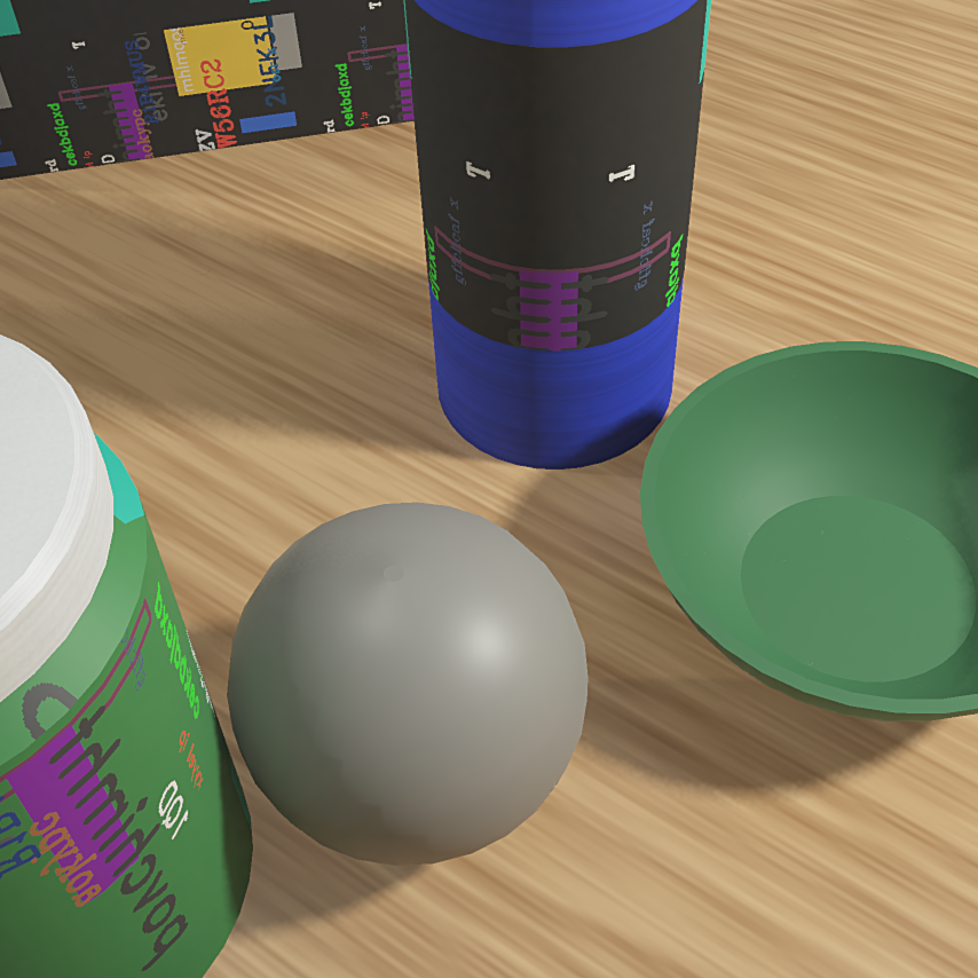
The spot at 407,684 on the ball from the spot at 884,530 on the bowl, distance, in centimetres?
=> 14
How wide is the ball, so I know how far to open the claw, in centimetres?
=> 6
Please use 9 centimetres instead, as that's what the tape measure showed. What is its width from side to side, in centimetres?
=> 9
